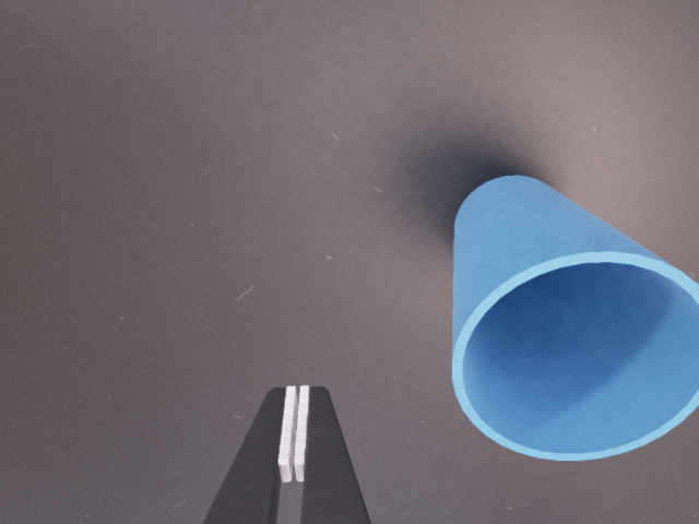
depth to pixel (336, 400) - 29.8 cm.
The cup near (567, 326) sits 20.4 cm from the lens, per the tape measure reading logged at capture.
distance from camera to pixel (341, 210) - 24.4 cm.
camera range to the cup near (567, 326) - 20.4 cm.
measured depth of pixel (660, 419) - 15.3 cm.
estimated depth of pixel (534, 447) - 16.1 cm.
